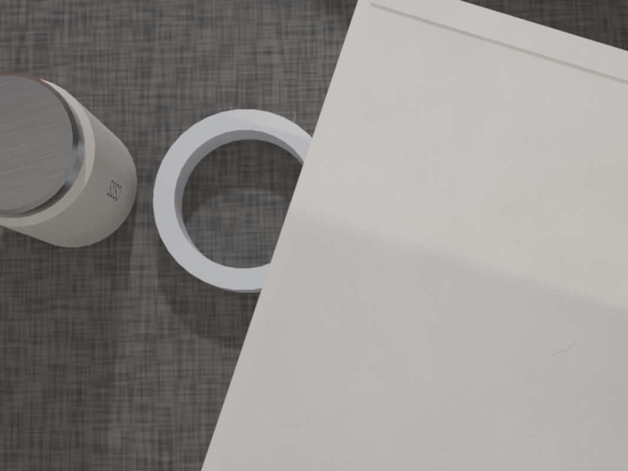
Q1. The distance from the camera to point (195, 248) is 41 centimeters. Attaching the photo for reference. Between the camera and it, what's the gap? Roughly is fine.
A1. 41 centimeters.

